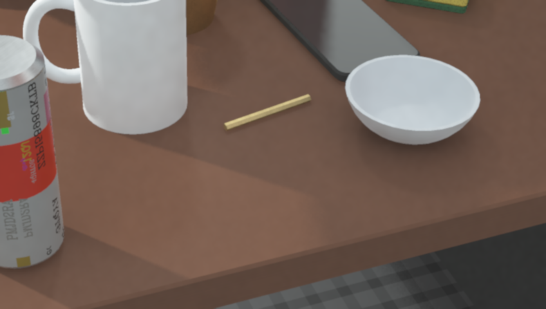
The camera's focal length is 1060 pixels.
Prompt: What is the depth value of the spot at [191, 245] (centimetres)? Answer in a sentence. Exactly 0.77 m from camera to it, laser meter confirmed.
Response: The z-distance from the camera to the spot at [191, 245] is 77 centimeters.

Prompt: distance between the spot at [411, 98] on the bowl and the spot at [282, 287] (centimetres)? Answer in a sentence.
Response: Measured in 3D, the distance from the spot at [411, 98] on the bowl to the spot at [282, 287] is 23.1 centimeters.

